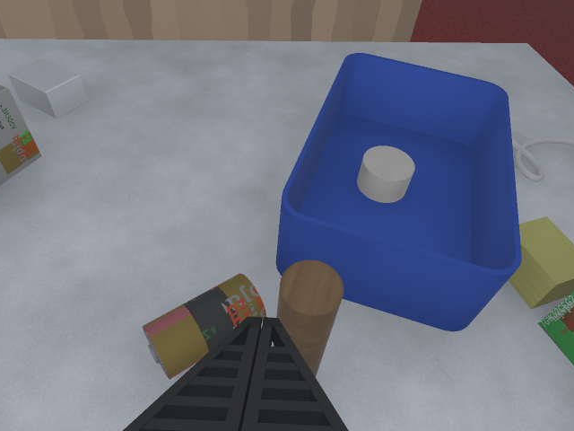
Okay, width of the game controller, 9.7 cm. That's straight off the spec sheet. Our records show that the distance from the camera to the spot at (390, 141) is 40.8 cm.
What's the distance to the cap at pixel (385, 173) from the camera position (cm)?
33.6

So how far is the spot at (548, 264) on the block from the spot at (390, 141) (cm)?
18.3

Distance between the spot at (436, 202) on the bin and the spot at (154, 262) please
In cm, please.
23.6

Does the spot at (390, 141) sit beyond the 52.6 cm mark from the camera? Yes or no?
no

